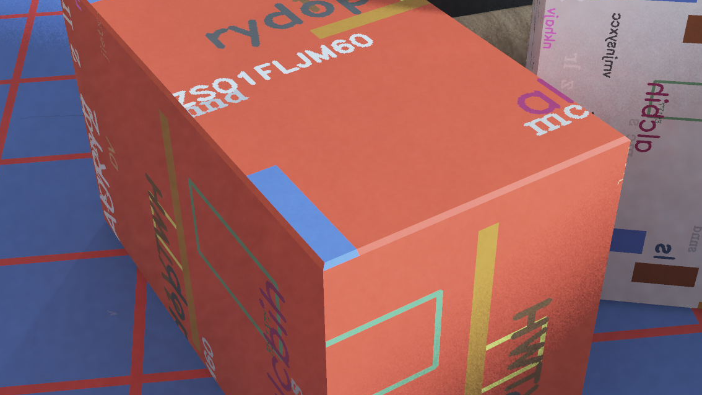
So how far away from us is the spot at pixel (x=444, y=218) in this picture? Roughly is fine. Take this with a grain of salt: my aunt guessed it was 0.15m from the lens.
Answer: About 0.17m
